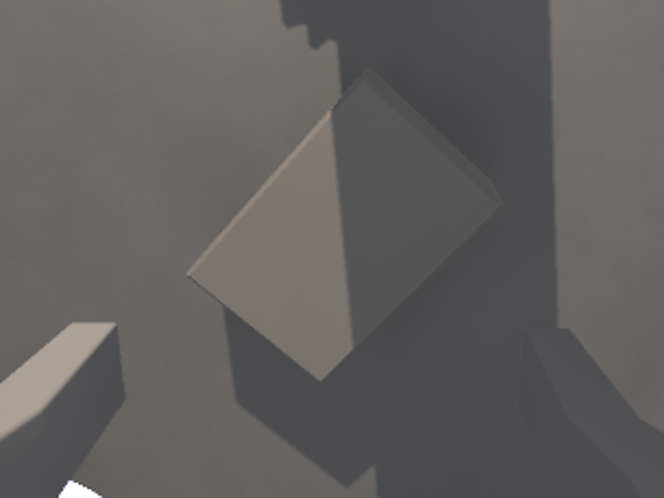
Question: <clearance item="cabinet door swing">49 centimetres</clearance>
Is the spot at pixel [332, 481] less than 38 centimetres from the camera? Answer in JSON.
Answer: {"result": true}

